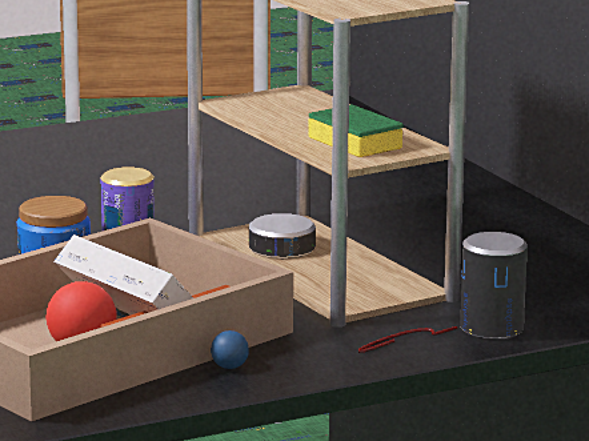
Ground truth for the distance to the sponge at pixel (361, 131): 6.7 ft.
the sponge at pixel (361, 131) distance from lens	6.7 ft
